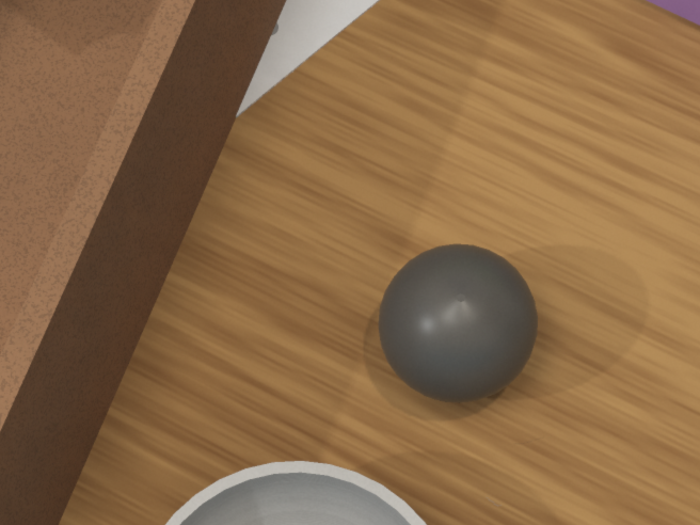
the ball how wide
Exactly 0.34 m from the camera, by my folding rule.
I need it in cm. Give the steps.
Distance ≈ 34.0 cm (as stated)
Opposite edges: (402, 267), (514, 379)
Apparent size = √((514 − 402)² + (379 − 267)²) = 158 px
Focal length ≈ 1440 px
True size = distance × apparent size ÷ focal length = 34.0 × 158 ÷ 1440 = 3.7 cm
